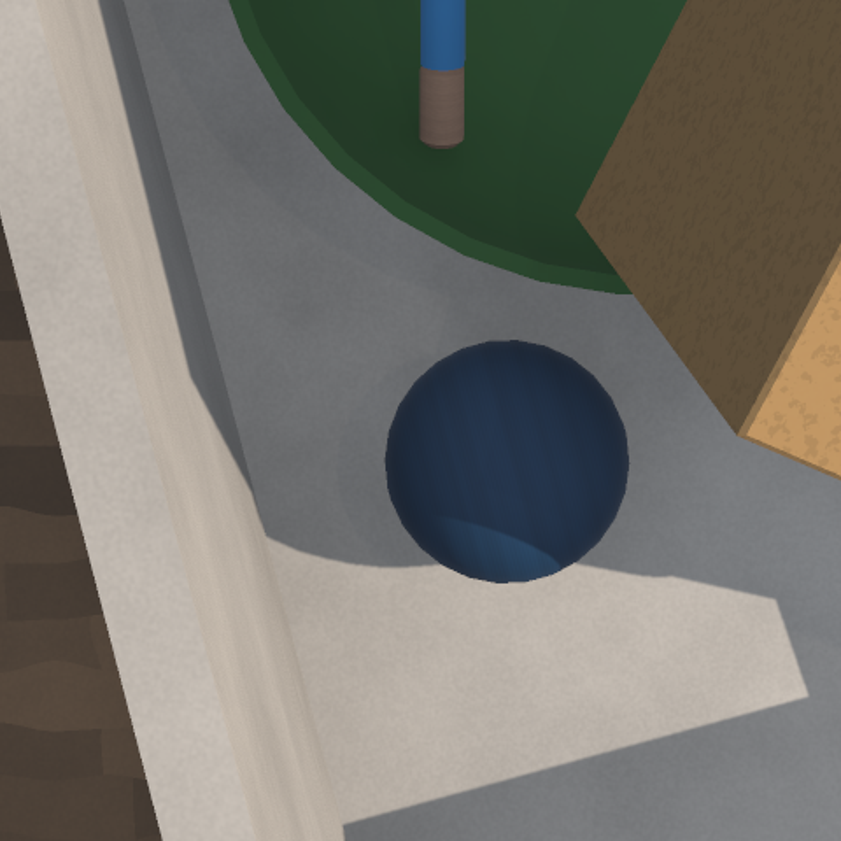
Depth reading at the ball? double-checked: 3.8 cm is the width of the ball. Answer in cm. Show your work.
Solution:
Actual size = 3.8 cm (your figure)
Opposite edges: (386, 461), (628, 461)
Size in pixels = 628 - 386 = 242 px
Focal length ≈ 3630 px
Distance = focal length · actual size / size in pixels = 3630 · 3.8 / 242 = 57.0 cm
